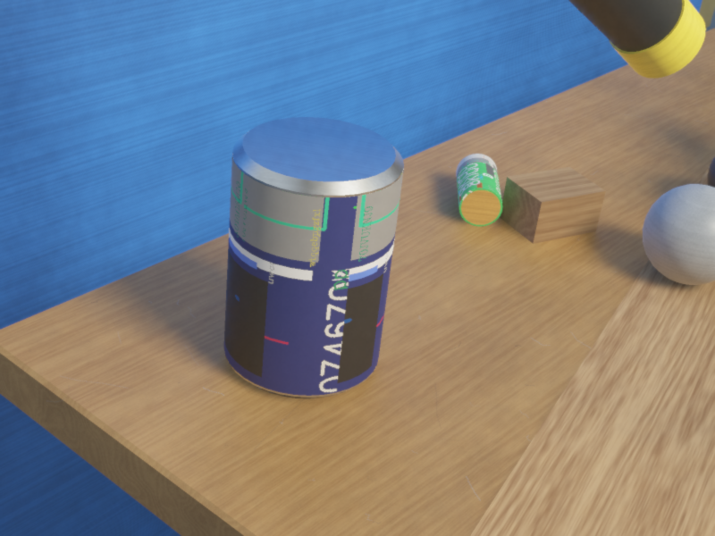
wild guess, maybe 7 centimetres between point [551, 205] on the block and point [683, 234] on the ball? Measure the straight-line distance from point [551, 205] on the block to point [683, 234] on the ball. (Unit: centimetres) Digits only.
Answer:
8
